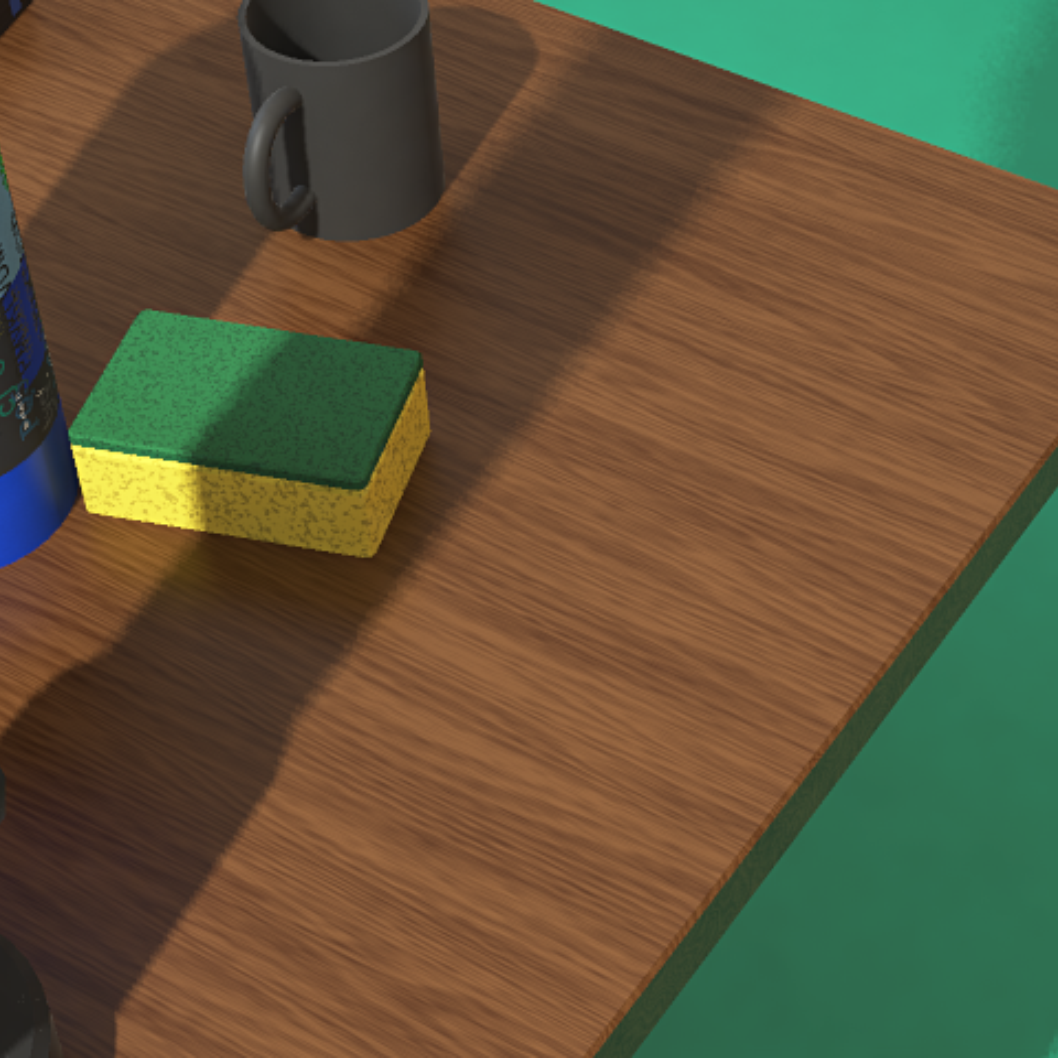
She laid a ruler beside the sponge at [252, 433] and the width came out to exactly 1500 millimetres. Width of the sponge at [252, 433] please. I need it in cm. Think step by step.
1500 millimetres can't be right, so I'll go by the picture.
Depth ≈ 94.3 cm
Endpoints: (232, 534), (265, 329)
Size in the image = sqrt((265 - 232)^2 + (534 - 329)^2) = 208 px
Focal length ≈ 2610 px
True size = depth * size in the image / focal length = 94.3 * 208 / 2610 = 7.5 cm
